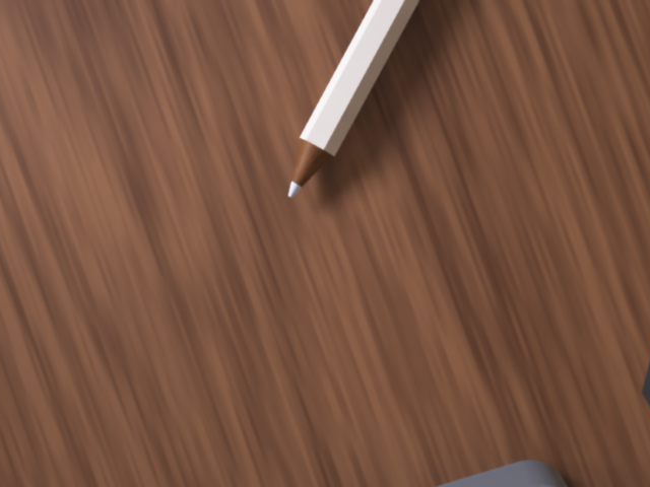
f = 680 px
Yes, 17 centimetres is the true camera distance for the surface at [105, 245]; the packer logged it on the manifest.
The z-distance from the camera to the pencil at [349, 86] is 15.3 centimetres.
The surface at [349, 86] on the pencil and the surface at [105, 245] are 7.2 centimetres apart.
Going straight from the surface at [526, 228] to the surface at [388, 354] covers 4.4 centimetres.
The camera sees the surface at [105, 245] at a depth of 17 centimetres.
